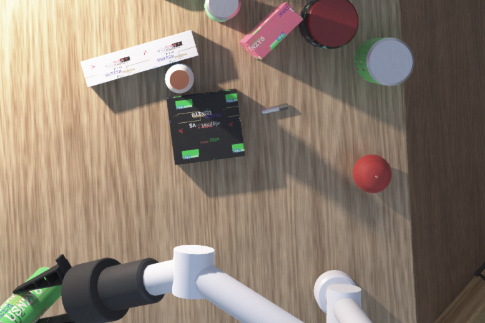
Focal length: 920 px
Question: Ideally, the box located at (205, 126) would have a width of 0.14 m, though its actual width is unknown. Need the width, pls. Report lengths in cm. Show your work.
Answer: Distance from the camera ≈ 148.0 cm
Edge pixels: (170, 131), (240, 122)
Apparent size = √((240 - 170)² + (131 - 122)²) = 71 px
Real size = distance from the camera · apparent size / focal length = 148.0 · 71 / 920 = 11.4 cm
